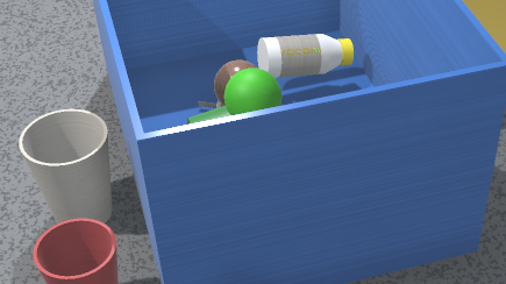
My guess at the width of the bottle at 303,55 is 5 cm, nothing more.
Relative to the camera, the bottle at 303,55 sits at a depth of 96.9 cm.
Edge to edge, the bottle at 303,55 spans 4.3 cm.
